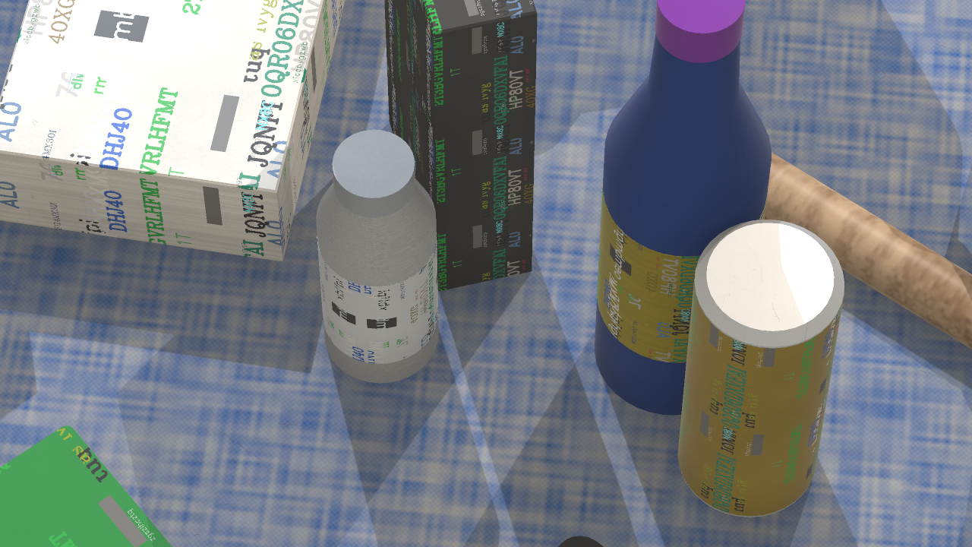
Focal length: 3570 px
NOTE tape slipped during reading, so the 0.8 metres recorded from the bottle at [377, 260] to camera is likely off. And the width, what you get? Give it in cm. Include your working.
Depth: about 133.4 cm
Edge pixels: (319, 259), (437, 253)
Apparent size = sqrt((437 - 319)^2 + (259 - 253)^2) = 118 px
Real size = depth * apparent size / focal length = 133.4 * 118 / 3570 = 4.4 cm
